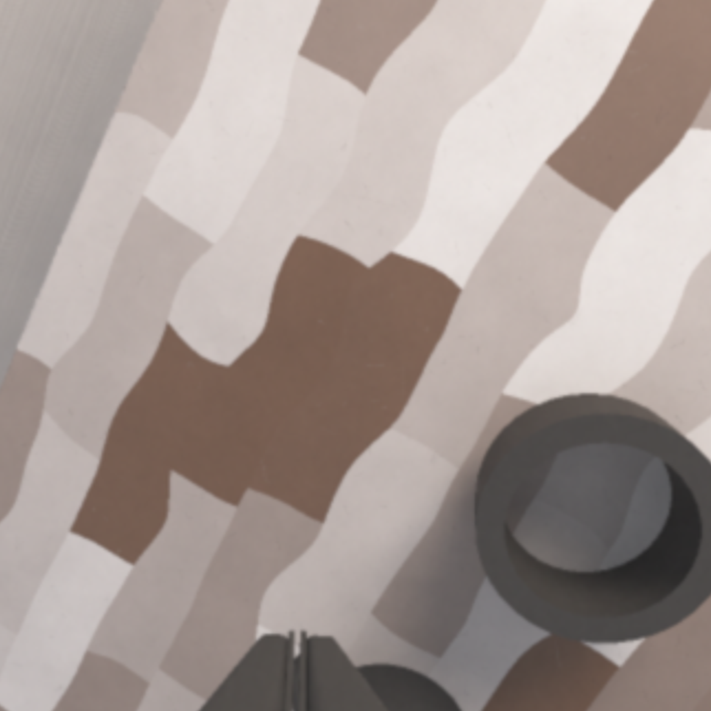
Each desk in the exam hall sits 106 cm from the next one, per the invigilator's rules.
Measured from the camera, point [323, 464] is 36 cm away.
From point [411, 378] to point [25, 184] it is 52 cm.
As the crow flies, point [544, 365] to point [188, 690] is 27 cm.
